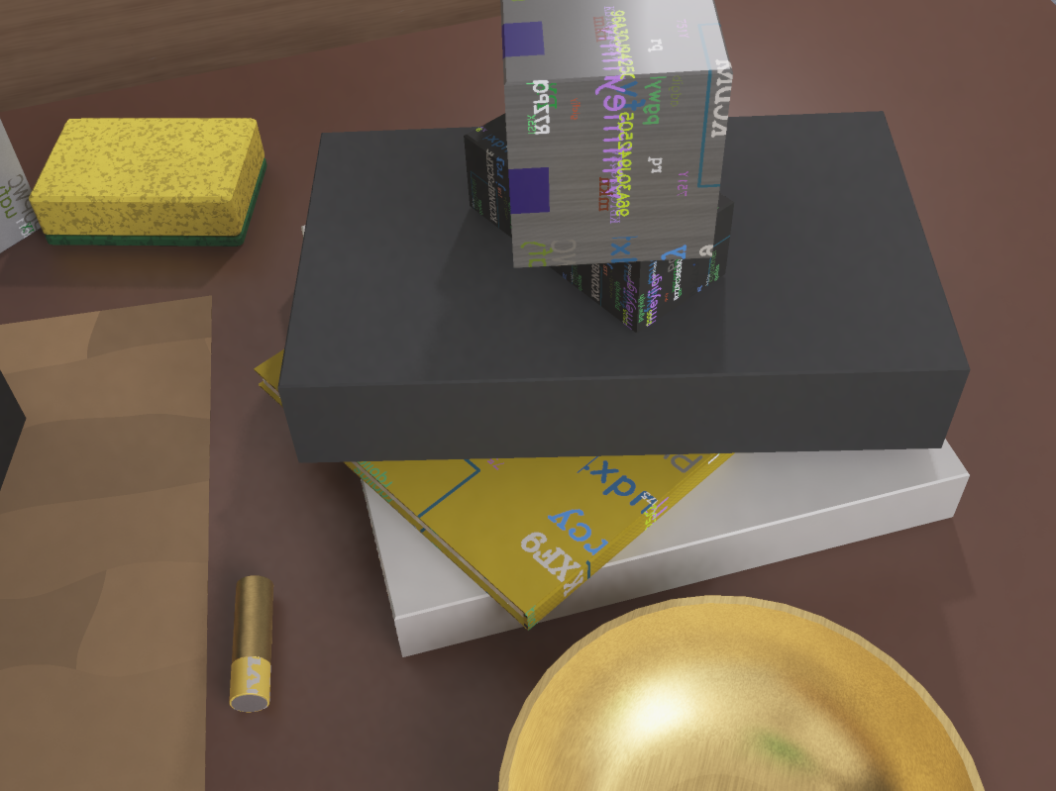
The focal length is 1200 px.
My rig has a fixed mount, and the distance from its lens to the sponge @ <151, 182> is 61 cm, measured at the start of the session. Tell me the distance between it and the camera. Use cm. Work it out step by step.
Depth ≈ 61.0 cm, as given
Answer: 61.0 cm
